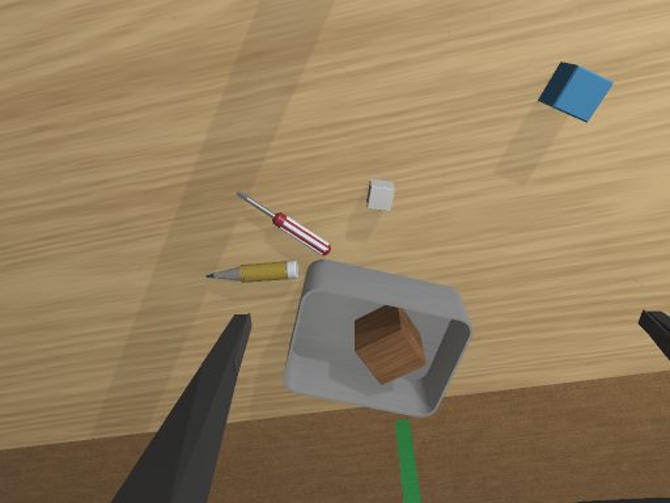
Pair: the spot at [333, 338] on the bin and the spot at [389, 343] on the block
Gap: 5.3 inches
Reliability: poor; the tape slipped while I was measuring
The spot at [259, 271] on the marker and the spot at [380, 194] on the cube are 5.5 inches apart.
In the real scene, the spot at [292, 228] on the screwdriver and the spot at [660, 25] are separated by 13.1 inches, point to point.
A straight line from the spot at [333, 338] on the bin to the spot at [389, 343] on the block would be 3.3 inches long.
